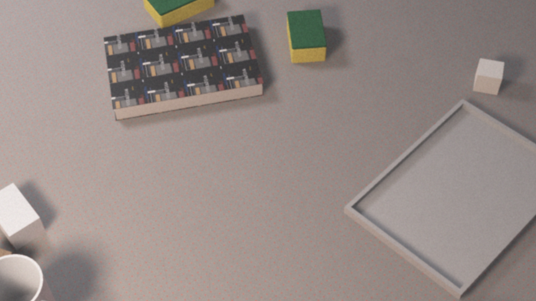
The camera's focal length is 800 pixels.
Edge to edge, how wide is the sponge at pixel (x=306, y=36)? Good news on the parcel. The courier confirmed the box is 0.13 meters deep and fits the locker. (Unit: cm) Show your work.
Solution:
Distance ≈ 136.4 cm
Edges: (288, 37), (324, 34)
Size in pixels = √((324 - 288)² + (37 - 34)²) = 36 px
Physical size = distance · size in pixels / focal length = 136.4 · 36 / 800 = 6.1 cm
